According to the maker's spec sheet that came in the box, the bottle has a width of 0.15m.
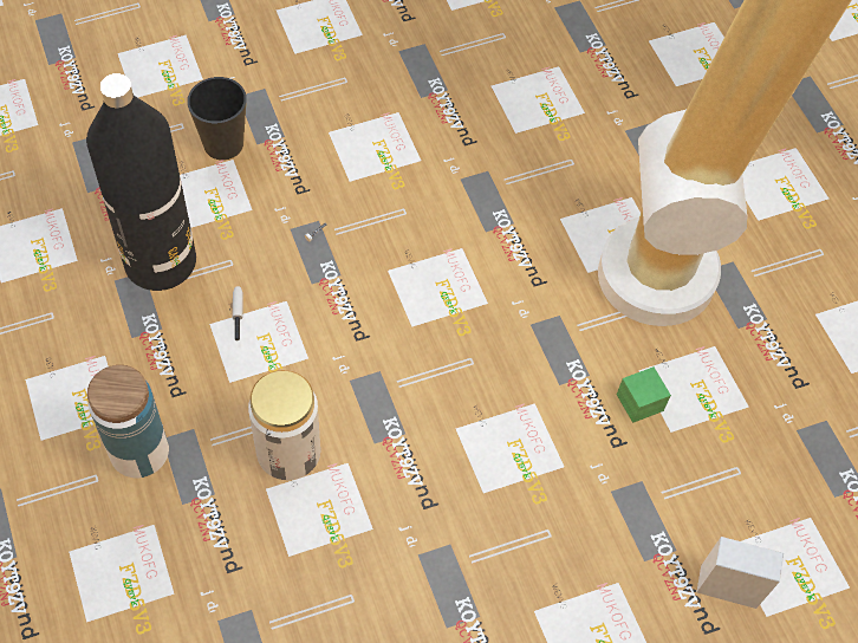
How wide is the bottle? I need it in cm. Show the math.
Real span ≈ 15.0 cm, as given
Answer: 15.0 cm
